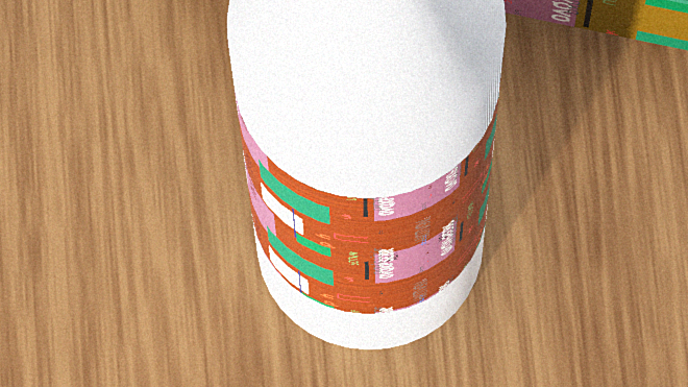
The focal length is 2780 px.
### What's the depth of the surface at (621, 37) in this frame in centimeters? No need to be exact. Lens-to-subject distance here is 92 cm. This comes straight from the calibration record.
92

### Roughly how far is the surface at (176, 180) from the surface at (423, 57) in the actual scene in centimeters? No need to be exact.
22

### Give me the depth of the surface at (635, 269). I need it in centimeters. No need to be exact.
89

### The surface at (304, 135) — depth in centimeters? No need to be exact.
72

